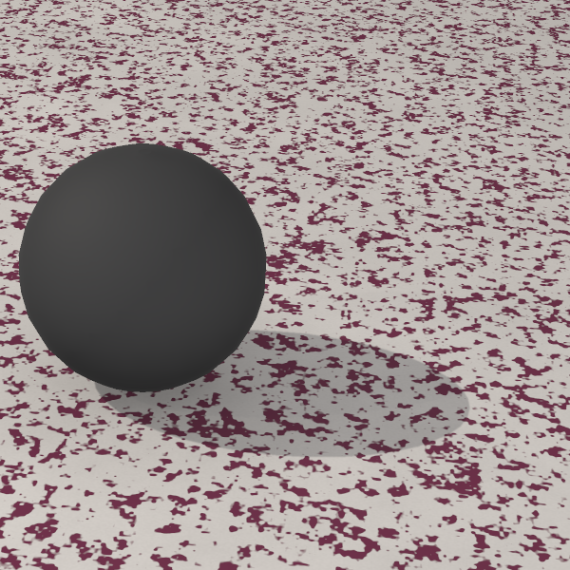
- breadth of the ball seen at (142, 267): 6.4 centimeters
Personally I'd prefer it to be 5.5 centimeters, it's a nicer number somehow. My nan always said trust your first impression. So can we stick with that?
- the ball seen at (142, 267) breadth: 6.4 centimeters
